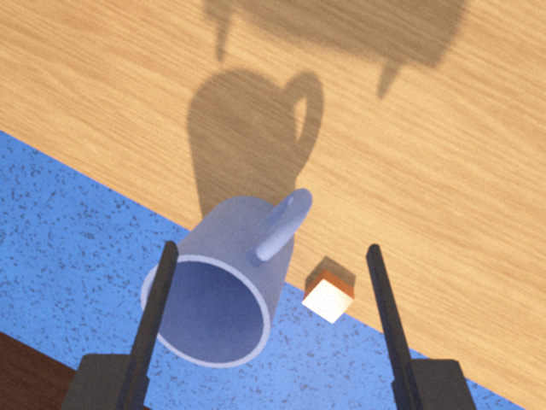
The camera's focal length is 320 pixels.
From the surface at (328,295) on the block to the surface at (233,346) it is 7.6 cm.
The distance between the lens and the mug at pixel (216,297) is 21.2 cm.
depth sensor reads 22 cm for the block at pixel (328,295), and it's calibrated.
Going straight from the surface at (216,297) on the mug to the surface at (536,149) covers 20.8 cm.
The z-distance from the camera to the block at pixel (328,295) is 22 cm.
